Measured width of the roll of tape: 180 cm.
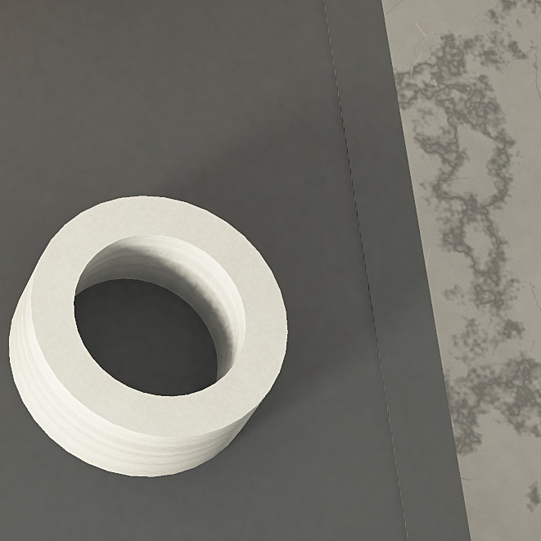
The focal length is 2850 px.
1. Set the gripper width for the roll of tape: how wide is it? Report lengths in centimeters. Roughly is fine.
About 5 cm, going by the photo. Is 180 cm a typo?
